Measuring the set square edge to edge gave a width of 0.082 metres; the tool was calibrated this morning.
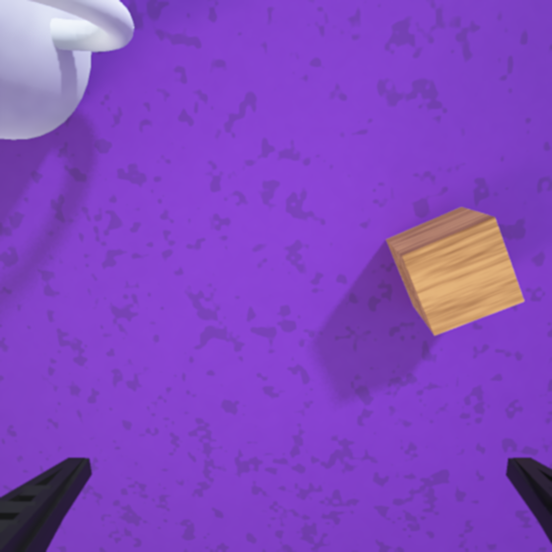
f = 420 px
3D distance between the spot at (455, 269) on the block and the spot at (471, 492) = 0.137 metres
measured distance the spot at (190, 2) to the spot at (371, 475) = 0.238 metres
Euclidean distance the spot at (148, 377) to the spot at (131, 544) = 0.111 metres
